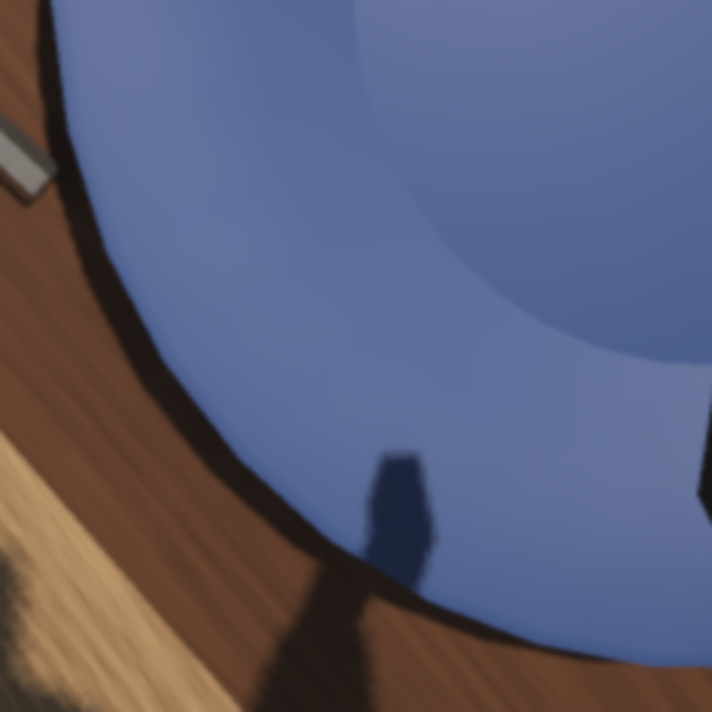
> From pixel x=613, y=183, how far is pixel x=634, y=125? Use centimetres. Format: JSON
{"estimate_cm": 1.2}
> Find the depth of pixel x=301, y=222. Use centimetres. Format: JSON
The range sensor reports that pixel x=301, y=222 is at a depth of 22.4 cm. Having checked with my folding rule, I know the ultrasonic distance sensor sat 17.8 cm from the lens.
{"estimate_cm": 22.4}
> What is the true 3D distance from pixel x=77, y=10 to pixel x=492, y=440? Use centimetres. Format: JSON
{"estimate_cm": 11.4}
